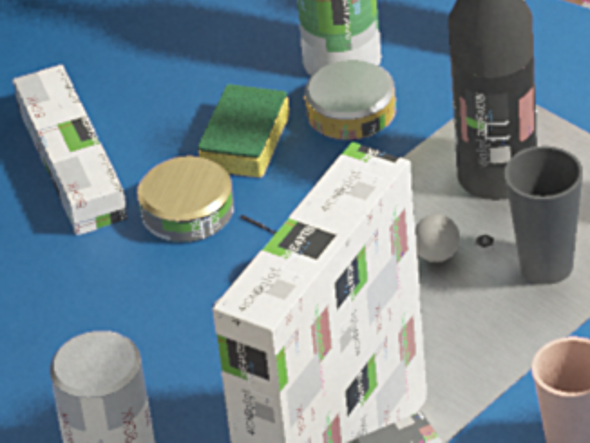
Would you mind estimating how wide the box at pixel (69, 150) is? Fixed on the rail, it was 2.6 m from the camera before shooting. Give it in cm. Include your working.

Depth = 260.0 cm (your figure)
Edge pixels: (44, 161), (95, 137)
Size in pixels = sqrt((95 - 44)**2 + (161 - 137)**2) = 56 px
Focal length ~ 2800 px
Real size = depth * size in pixels / focal length = 260.0 * 56 / 2800 = 5.2 cm
